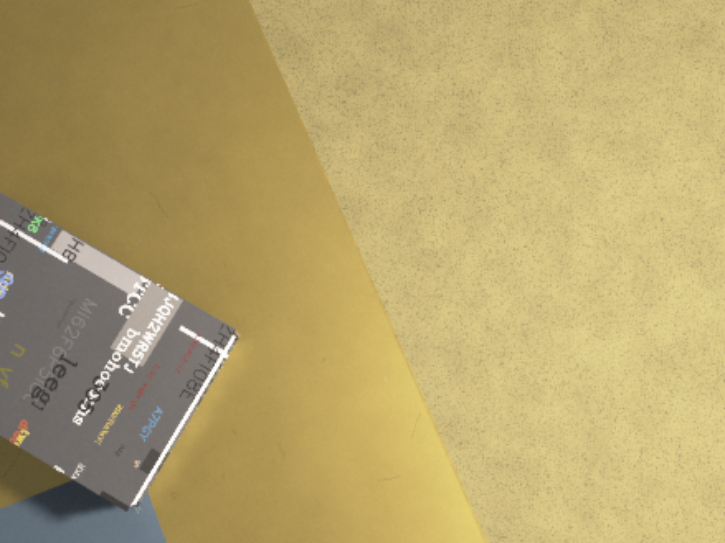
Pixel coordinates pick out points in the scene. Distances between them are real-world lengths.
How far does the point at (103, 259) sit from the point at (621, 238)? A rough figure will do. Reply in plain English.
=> It comes to 1.06 m.
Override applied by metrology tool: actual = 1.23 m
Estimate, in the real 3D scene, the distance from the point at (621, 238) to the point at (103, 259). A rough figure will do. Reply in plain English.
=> The answer is 1.23 m.
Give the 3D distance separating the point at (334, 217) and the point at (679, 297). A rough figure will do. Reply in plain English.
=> Straight line: 1.14 m.
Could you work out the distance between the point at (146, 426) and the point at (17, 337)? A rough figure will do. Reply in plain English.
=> I get 0.11 m.
